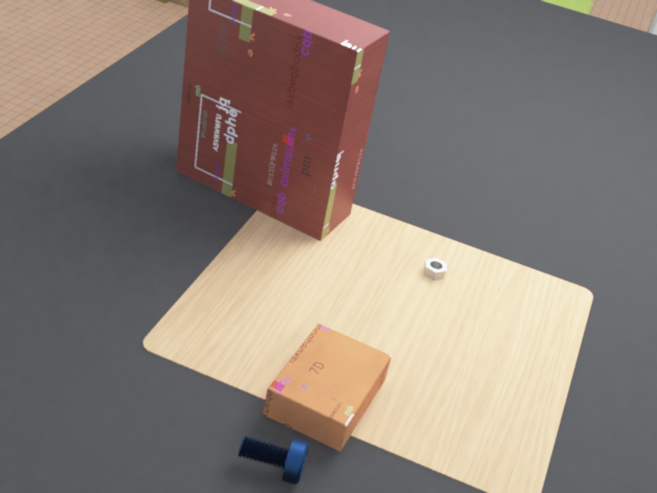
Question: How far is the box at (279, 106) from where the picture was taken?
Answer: 84.1 cm

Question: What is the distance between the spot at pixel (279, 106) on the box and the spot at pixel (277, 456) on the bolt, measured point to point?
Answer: 33 cm

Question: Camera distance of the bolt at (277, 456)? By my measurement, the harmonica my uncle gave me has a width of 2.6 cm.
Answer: 65.4 cm

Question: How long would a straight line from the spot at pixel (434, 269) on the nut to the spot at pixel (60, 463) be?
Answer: 38.4 cm

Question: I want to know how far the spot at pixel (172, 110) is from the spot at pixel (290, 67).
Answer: 26.7 cm

